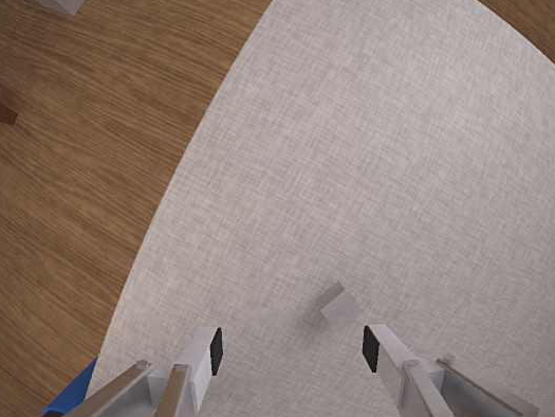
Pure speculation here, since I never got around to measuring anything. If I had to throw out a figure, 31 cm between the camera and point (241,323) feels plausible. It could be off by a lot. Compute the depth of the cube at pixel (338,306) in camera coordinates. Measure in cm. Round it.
38

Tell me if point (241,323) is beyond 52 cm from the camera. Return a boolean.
false

